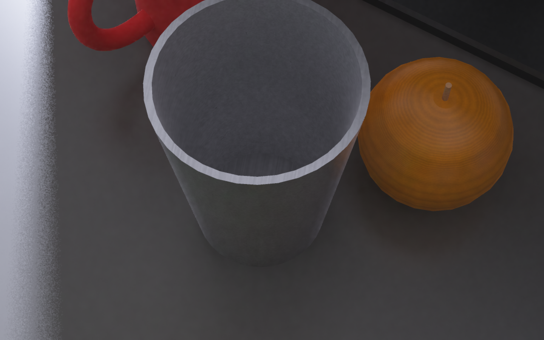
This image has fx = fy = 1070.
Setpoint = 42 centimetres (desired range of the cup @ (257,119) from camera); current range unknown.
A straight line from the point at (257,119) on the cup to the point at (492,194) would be 11 centimetres long.
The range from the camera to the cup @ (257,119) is 45 centimetres.
